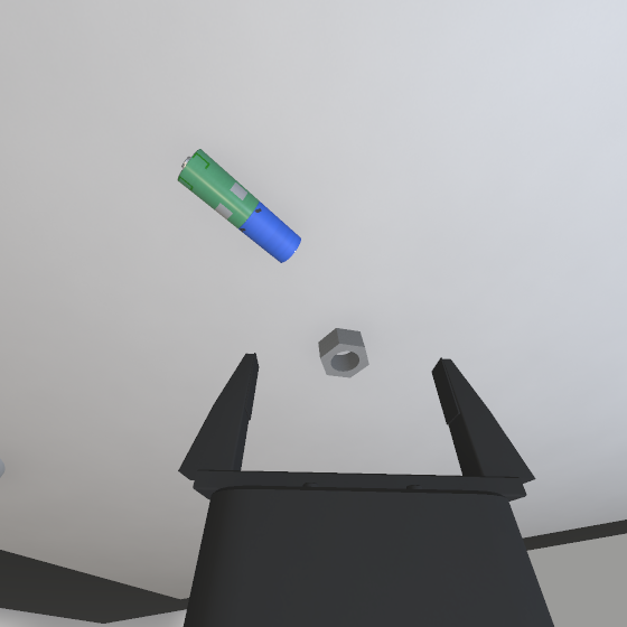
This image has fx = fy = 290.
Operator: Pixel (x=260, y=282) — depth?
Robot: 0.146 metres.
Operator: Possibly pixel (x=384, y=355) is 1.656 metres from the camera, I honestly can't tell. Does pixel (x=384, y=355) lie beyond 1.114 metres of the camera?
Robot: Nope.
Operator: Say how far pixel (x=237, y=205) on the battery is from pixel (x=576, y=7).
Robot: 0.128 metres.
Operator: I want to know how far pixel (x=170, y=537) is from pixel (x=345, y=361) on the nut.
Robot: 0.352 metres.
